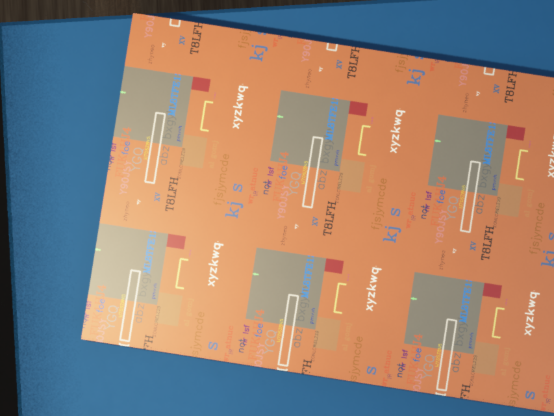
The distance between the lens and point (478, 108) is 94.9 centimeters.
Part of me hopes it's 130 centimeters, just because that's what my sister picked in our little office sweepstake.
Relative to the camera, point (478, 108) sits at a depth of 94.9 centimeters.
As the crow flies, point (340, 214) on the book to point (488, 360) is 9.3 centimeters.
